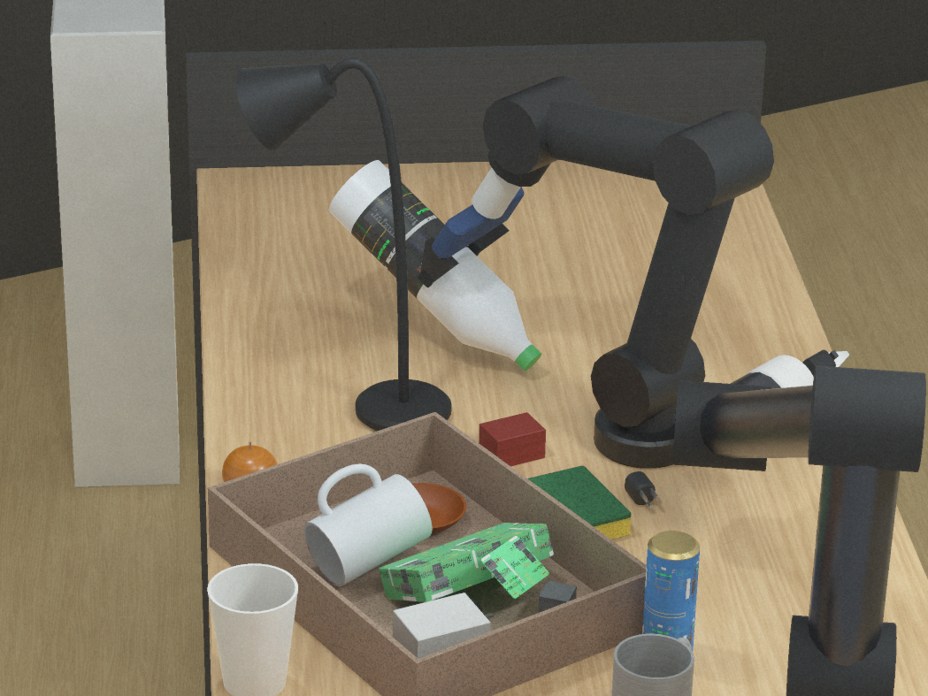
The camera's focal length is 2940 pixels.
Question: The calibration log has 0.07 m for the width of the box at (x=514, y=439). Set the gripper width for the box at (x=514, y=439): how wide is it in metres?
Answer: 0.07 m.

